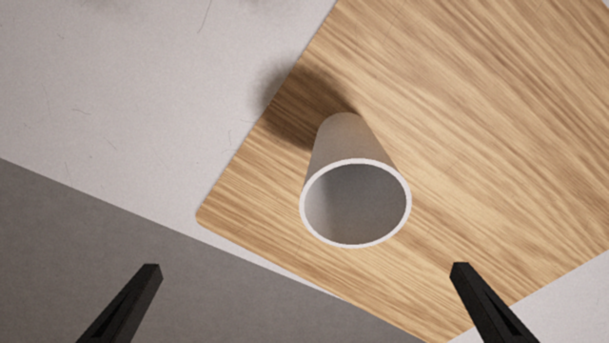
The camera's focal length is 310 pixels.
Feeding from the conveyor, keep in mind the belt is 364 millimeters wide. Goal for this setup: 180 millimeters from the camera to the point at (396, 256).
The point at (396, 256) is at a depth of 355 millimeters.
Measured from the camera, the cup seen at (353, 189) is 254 millimeters away.
